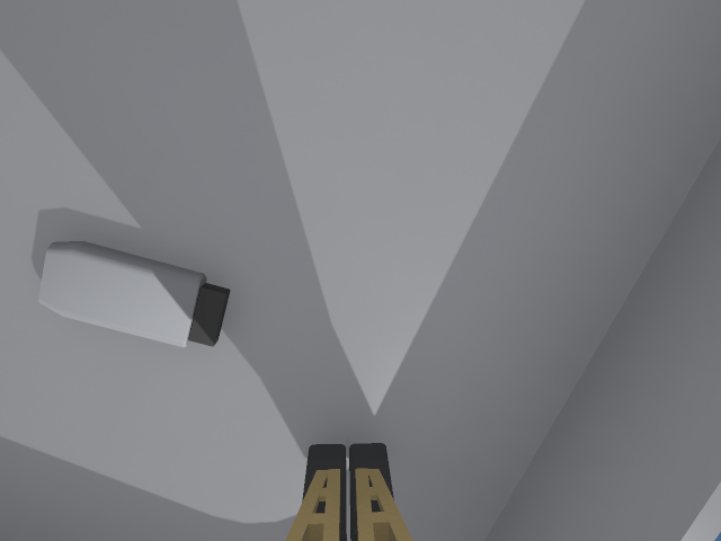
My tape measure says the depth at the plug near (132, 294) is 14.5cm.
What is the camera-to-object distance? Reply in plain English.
14.5cm from the camera.

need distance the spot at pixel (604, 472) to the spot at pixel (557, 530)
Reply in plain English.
Straight line: 2.3cm.

